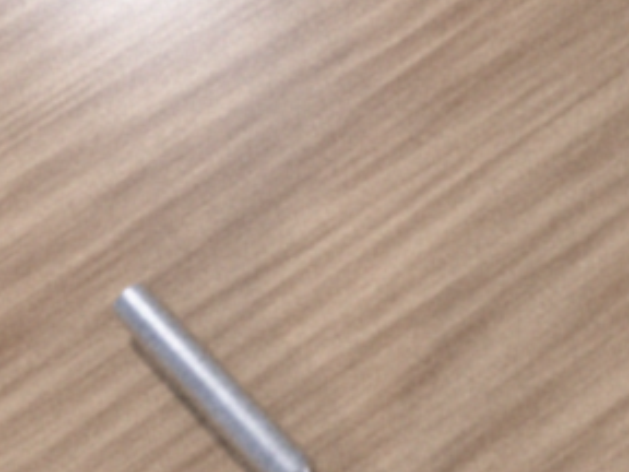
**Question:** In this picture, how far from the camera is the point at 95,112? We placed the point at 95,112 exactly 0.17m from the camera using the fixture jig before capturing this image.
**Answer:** 0.17m from the camera.

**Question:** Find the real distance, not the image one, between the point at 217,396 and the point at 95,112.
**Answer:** I get 0.049m.

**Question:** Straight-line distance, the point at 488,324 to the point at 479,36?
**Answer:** I get 0.041m.

